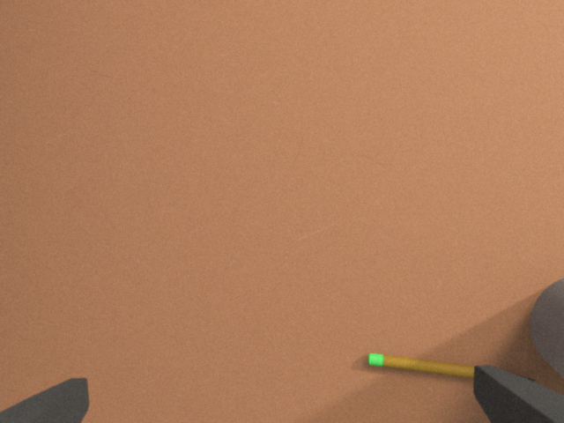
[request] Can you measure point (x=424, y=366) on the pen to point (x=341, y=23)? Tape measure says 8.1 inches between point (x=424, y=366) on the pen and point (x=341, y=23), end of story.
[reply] No need to estimate: it's 8.1 inches.
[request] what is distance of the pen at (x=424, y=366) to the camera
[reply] Depth: 9.6 inches.
